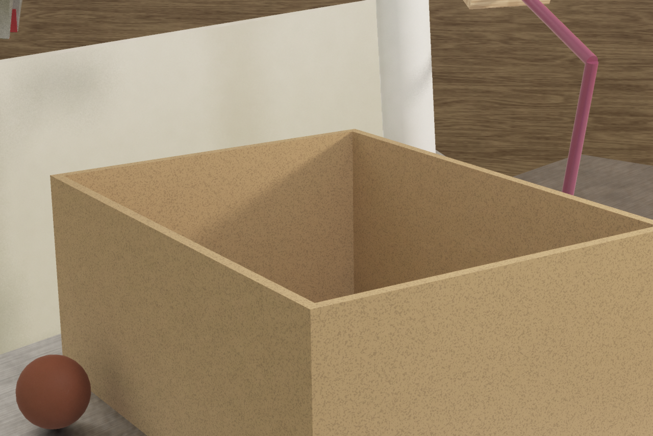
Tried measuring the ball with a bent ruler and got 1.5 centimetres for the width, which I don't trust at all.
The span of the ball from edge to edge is 5.5 centimetres.
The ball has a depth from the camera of 105.3 centimetres.
